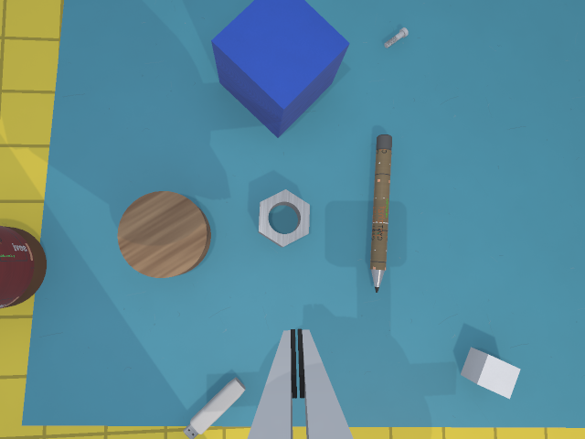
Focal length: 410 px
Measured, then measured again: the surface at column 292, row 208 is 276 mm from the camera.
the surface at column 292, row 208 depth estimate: 276 mm
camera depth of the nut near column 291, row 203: 260 mm
